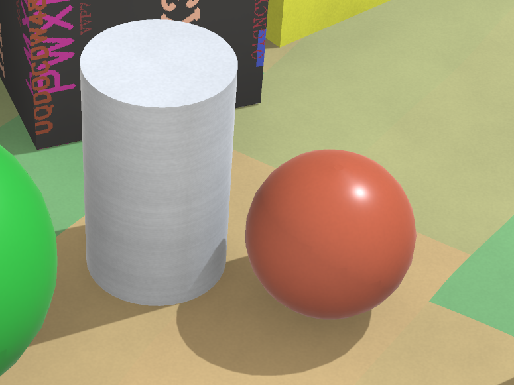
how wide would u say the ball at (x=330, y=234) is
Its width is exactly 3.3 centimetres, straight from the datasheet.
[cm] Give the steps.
Physical size = 3.3 cm, as given
Answer: 3.3 cm
